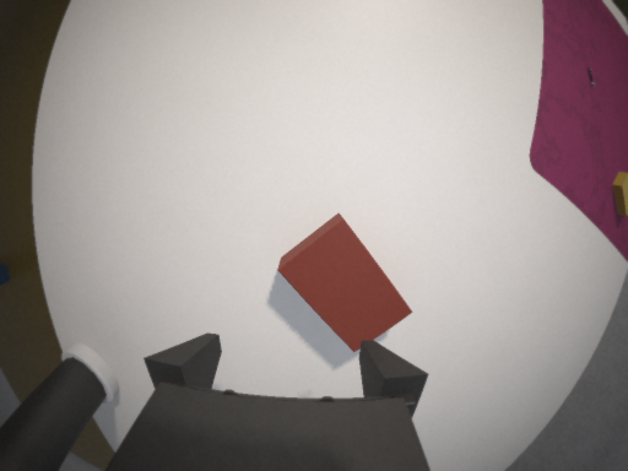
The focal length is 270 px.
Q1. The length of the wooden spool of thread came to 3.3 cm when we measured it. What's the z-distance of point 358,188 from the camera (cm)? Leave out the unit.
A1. 18.8

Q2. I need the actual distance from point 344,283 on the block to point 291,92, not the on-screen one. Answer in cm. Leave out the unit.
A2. 13.9

